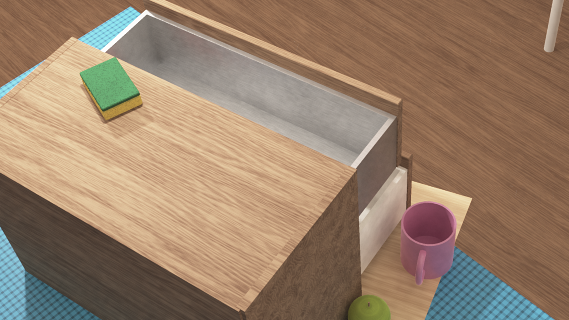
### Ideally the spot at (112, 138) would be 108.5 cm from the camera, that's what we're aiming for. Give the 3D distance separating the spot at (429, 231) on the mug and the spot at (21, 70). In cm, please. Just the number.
166.6

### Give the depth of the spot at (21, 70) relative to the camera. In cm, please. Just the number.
266.6

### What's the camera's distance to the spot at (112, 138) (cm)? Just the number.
118.9

